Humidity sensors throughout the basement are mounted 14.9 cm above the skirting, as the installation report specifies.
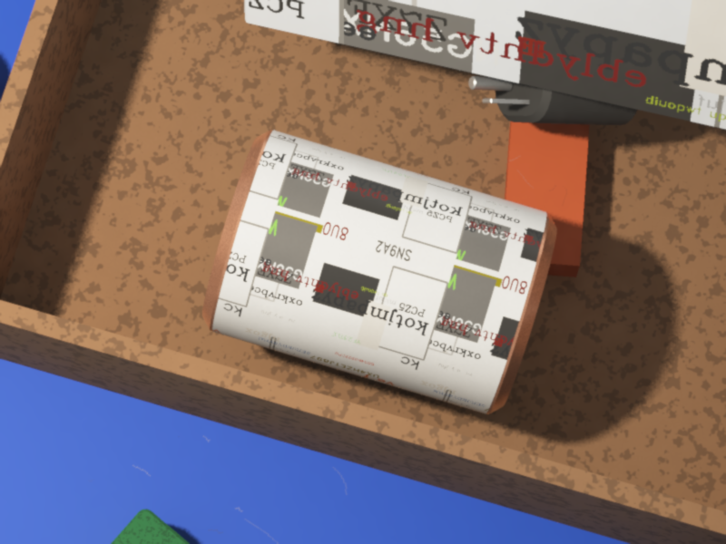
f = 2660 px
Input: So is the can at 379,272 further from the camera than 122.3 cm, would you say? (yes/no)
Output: no
